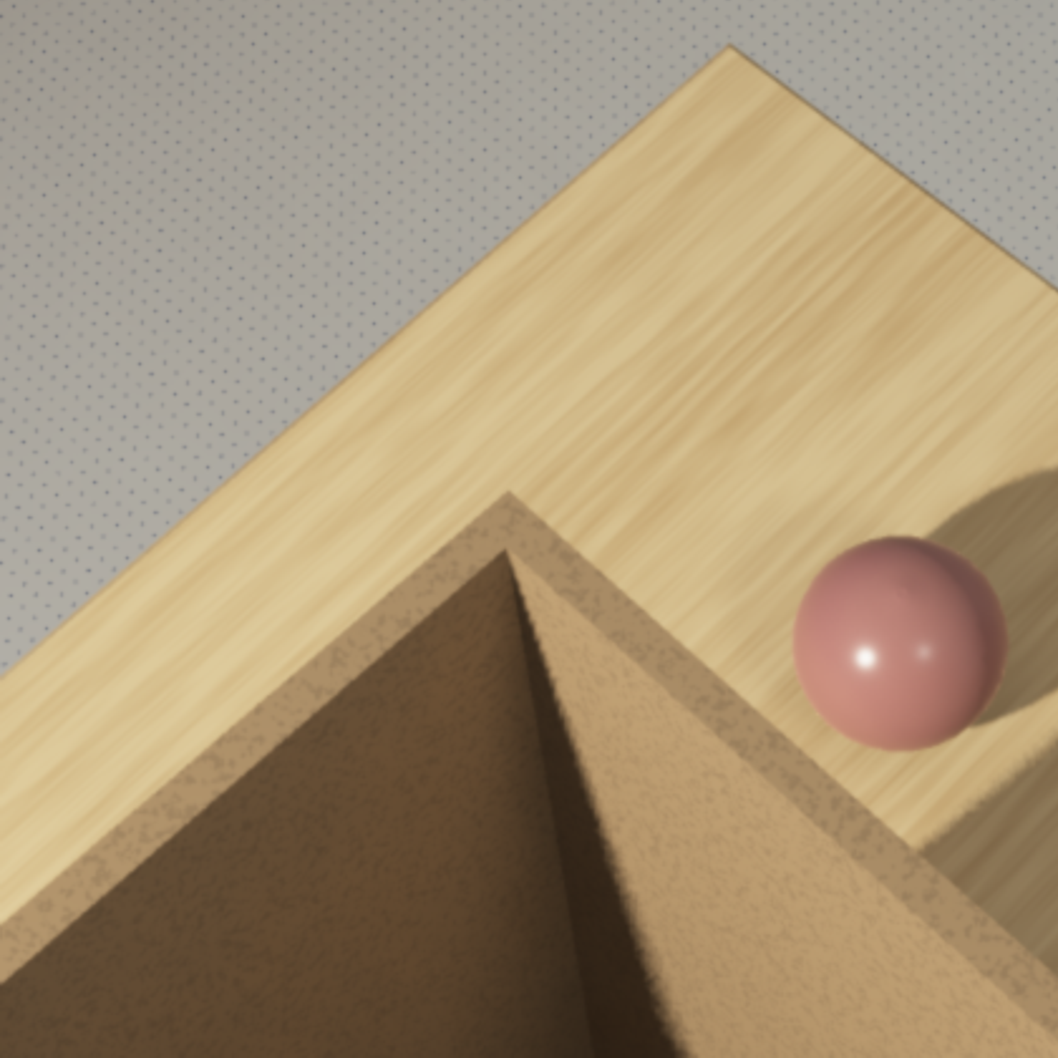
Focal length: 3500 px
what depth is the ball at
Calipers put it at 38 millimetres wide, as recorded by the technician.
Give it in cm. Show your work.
True span ≈ 3.8 cm (your figure)
Edge pixels: (794, 643), (1006, 643)
Span in pixels = 1006 − 794 = 212 px
Distance from the camera = focal length × true span ÷ span in pixels = 3500 × 3.8 ÷ 212 = 62.7 cm
